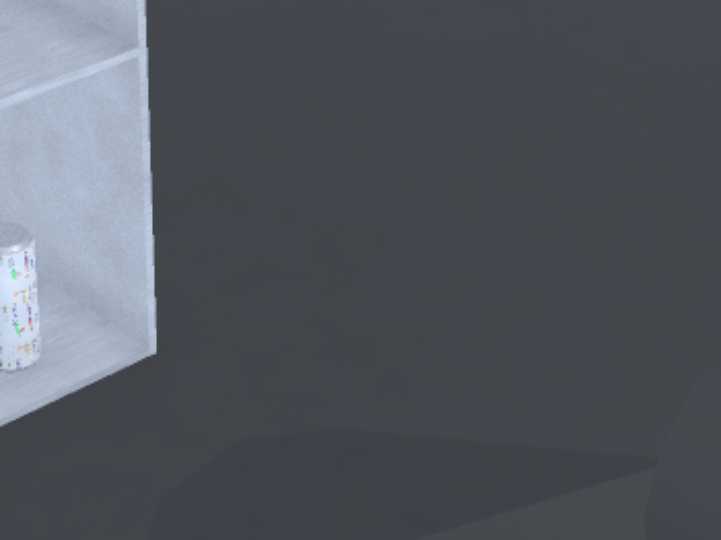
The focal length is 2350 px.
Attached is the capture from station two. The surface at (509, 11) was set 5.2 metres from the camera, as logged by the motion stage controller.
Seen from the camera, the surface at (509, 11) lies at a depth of 5.2 metres.
